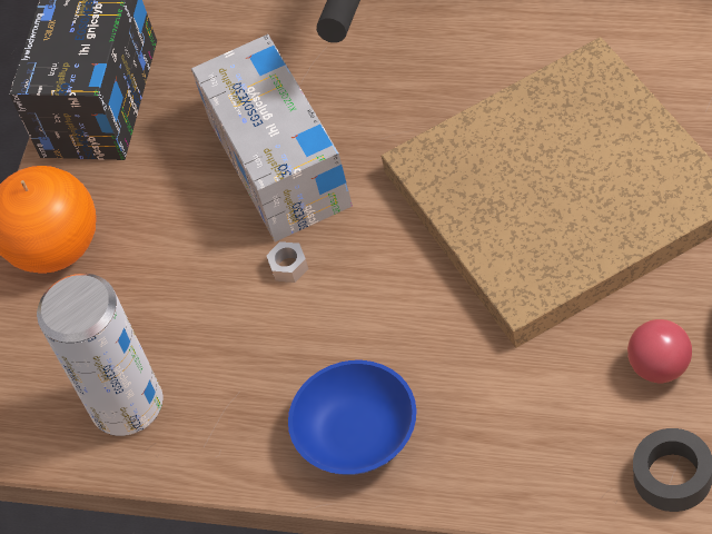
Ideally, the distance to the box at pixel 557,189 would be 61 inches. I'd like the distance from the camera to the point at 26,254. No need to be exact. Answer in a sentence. The camera sees the point at 26,254 at a depth of 51 inches.
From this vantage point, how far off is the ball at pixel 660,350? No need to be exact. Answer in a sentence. The camera sees the ball at pixel 660,350 at a depth of 46 inches.
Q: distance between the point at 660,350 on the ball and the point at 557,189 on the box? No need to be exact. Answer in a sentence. The Euclidean distance from the point at 660,350 on the ball to the point at 557,189 on the box measures 6 inches.
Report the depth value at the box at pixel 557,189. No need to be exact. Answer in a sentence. The box at pixel 557,189 is at a depth of 51 inches.
